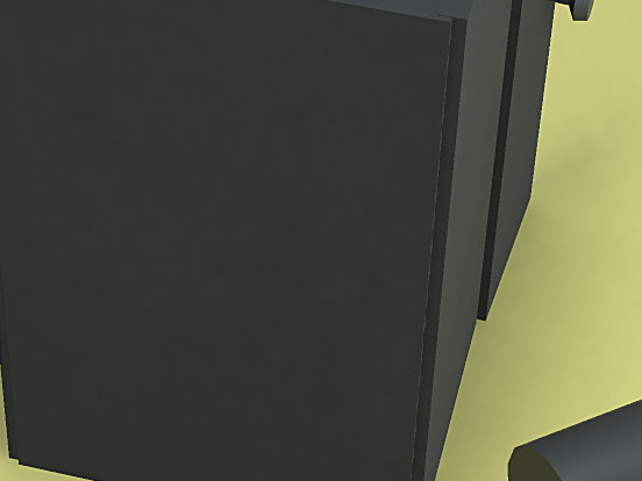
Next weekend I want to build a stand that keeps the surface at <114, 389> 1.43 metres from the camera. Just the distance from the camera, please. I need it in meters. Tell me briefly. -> The camera is 1.5 metres from the surface at <114, 389>.
